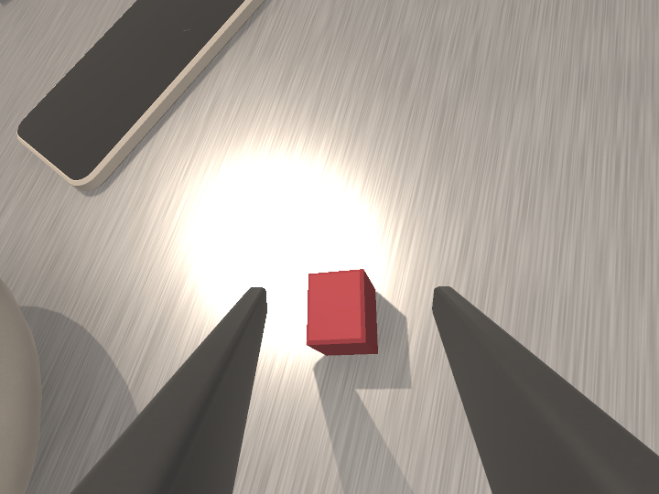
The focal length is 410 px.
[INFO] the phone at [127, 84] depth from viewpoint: 20.5 centimeters
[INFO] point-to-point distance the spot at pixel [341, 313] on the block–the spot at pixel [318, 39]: 14 centimeters
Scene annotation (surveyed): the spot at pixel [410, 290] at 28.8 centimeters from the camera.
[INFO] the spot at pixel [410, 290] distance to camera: 28.8 centimeters
